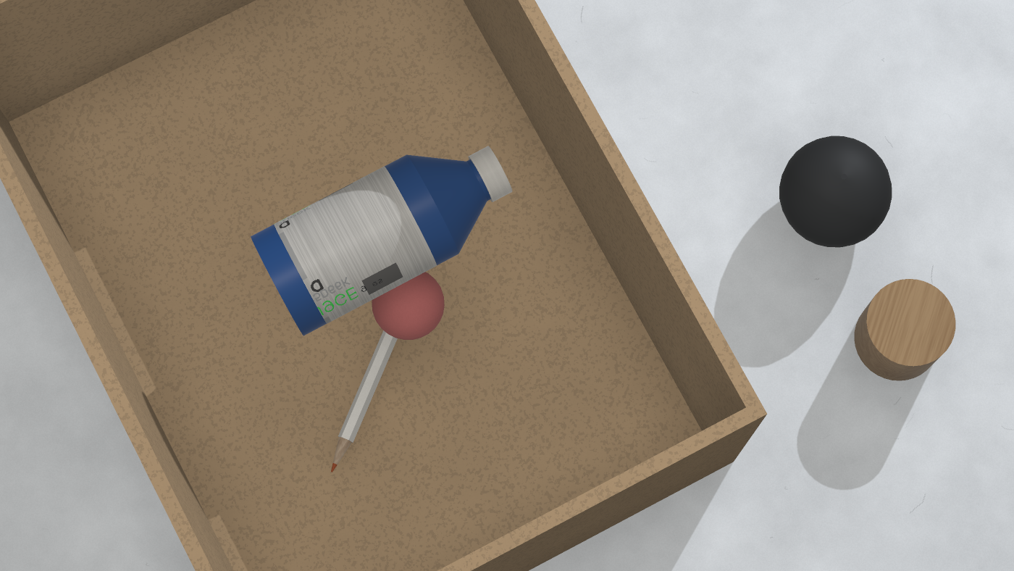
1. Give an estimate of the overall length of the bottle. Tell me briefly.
Maybe 0.15 m.
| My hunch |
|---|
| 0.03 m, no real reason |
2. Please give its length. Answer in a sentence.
I make the bottle about 0.15 m.
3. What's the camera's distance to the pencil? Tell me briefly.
Depth: 1.33 m.
